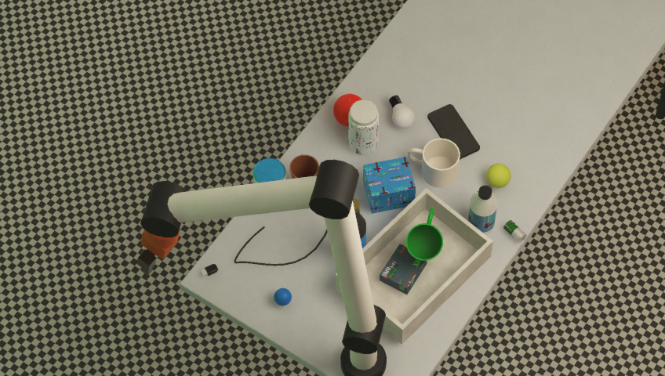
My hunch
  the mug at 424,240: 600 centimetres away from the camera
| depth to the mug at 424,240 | 411 centimetres |
